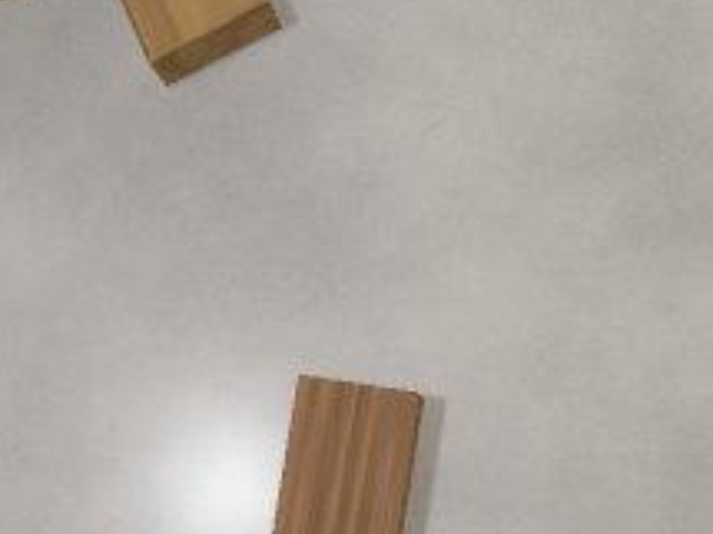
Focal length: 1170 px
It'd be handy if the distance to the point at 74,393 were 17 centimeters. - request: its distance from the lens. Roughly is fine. 24 centimeters.
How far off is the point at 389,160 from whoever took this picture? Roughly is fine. 25 centimeters.
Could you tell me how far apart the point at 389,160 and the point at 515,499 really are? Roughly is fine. 7 centimeters.
